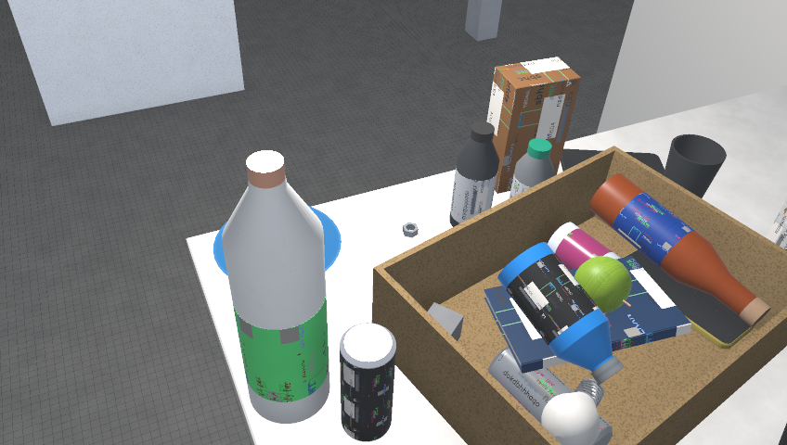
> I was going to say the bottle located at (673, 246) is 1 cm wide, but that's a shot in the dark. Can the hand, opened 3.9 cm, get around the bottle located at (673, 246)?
no
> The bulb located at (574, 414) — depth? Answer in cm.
about 62.1 cm
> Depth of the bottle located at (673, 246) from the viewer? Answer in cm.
about 79.2 cm
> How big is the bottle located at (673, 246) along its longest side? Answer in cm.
about 23.3 cm
